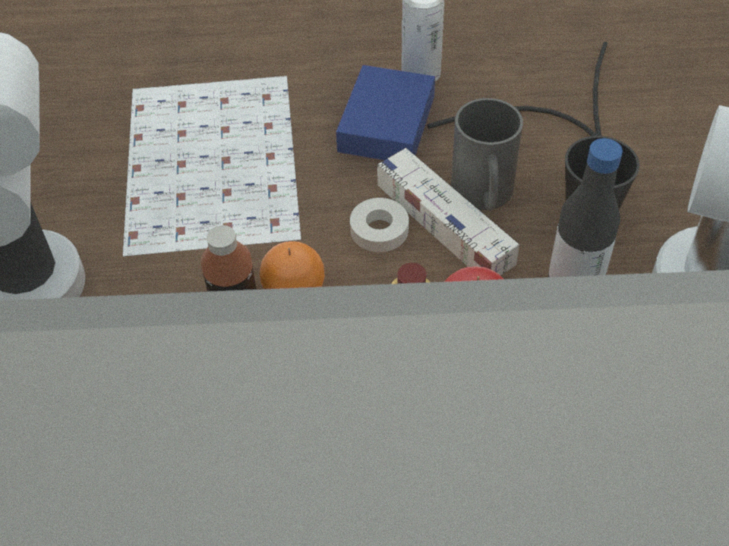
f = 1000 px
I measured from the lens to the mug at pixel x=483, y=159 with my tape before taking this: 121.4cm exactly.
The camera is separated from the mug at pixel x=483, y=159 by 121.4cm.
